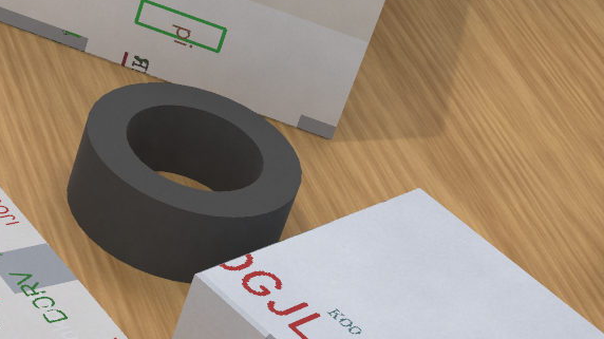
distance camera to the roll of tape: 47.1 cm
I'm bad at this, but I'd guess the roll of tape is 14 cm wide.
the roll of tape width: 4.9 cm
